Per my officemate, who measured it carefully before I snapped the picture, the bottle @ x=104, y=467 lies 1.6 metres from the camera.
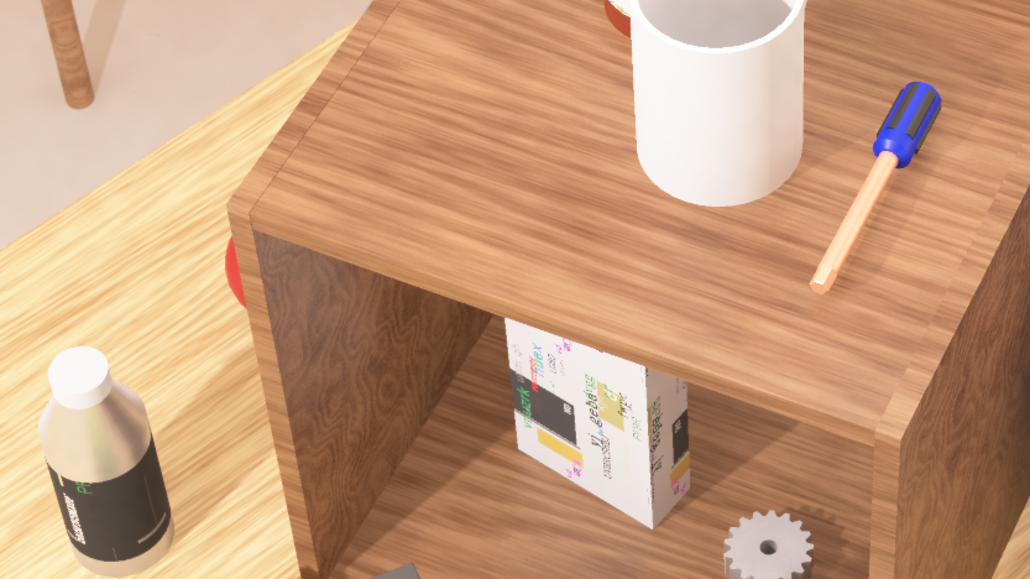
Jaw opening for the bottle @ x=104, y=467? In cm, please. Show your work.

Depth = 160.0 cm, as given
Endpoints: (51, 475), (155, 447)
Size in pixels = sqrt((155 - 51)^2 + (475 - 447)^2) = 108 px
Focal length ≈ 3180 px
Real size = depth * size in pixels / focal length = 160.0 * 108 / 3180 = 5.4 cm
